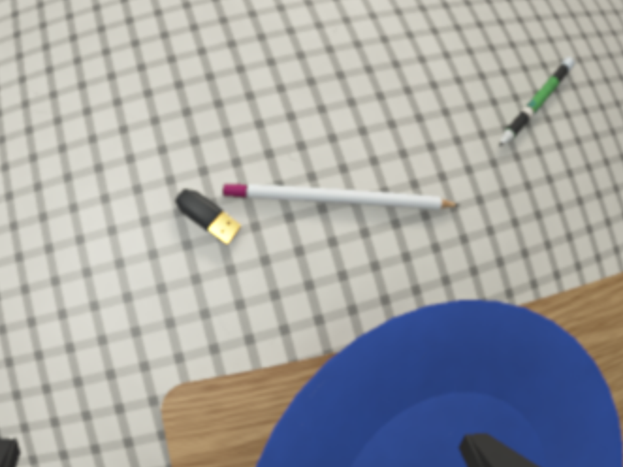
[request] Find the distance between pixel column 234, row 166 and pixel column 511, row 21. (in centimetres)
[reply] Approximately 22.1 cm
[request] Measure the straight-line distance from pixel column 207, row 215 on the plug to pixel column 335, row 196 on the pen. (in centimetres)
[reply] Approximately 6.7 cm
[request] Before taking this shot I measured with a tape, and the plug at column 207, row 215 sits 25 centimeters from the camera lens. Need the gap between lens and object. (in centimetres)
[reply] 25 cm
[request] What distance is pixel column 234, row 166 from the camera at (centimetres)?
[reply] Approximately 26.8 cm
